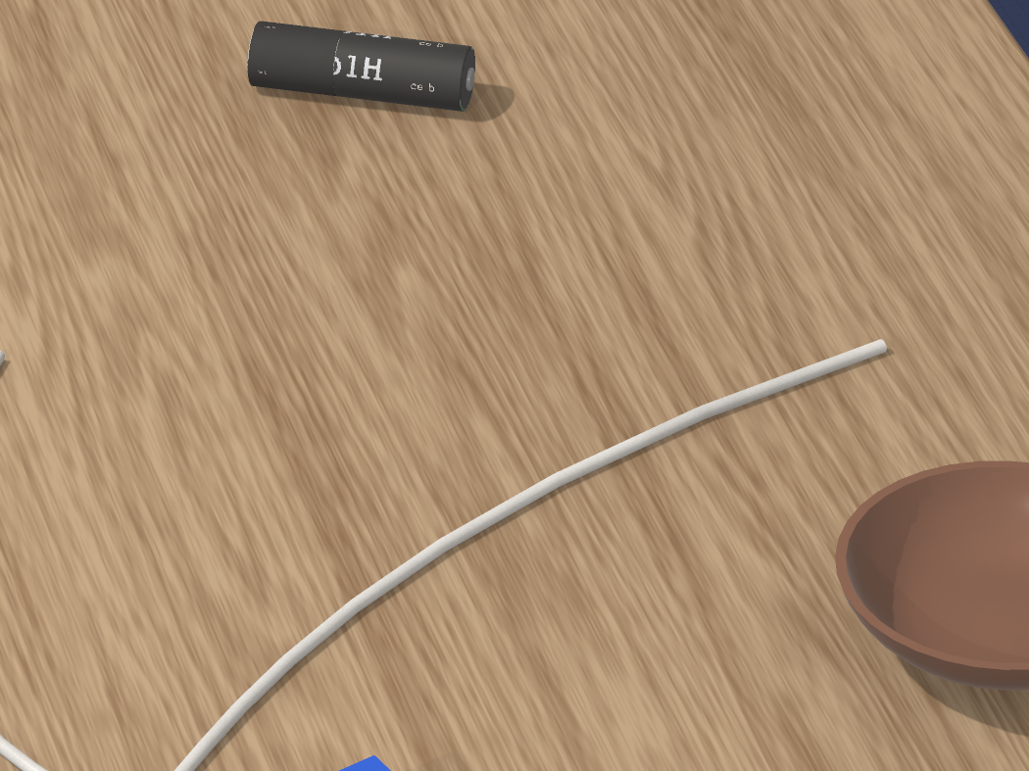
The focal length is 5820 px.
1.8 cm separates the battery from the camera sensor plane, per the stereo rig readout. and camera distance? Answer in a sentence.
That 1.8 cm doesn't fit this picture. I'd estimate 1.84 m.
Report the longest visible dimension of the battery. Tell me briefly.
About 0.07 m.
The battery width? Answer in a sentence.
It's about 0.02 m across.
